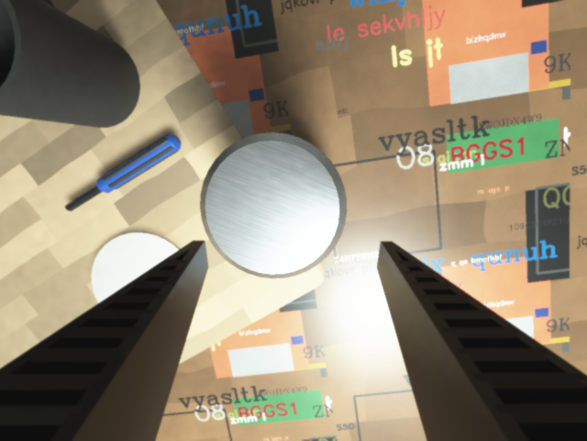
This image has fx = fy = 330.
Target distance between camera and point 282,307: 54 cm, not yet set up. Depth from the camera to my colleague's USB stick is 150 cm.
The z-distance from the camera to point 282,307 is 29.1 cm.
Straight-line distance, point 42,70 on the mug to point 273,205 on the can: 13.8 cm.
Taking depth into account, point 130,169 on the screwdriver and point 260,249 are 15.6 cm apart.
